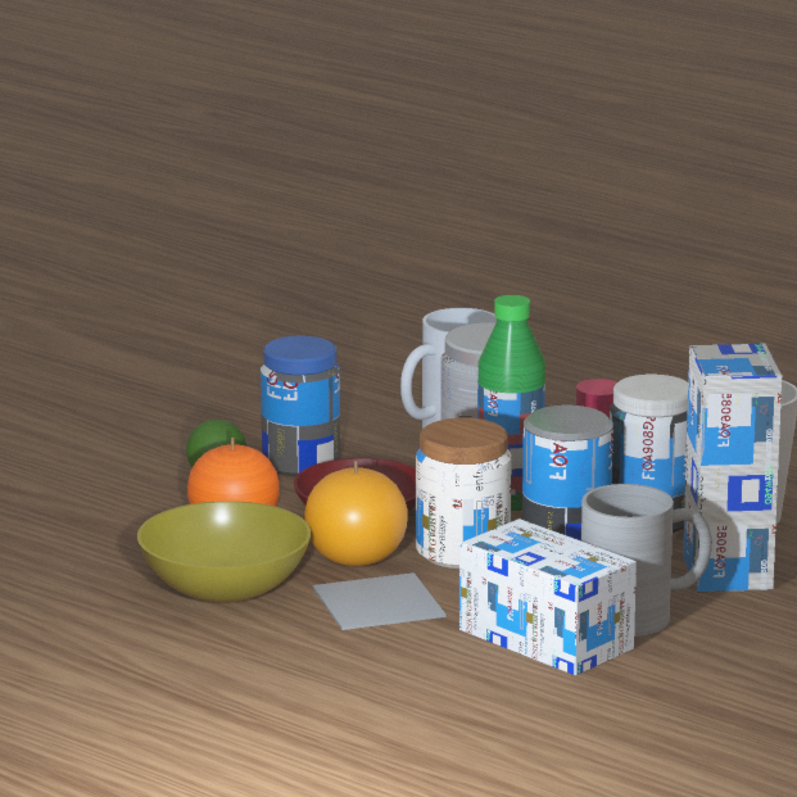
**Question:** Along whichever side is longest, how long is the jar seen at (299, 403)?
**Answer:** About 12 cm

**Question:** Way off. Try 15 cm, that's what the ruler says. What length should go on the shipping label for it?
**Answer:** 15 cm

